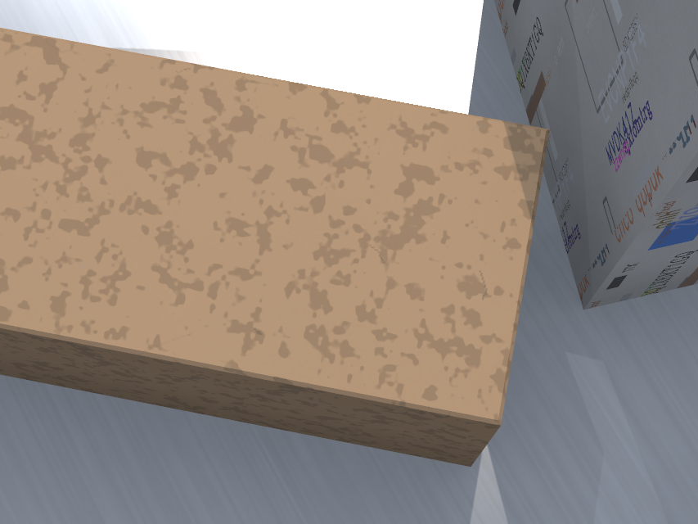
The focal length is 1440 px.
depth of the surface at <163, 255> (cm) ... 30
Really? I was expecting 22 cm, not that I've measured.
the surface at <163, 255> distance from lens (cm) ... 30
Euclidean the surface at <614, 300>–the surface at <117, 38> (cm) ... 15
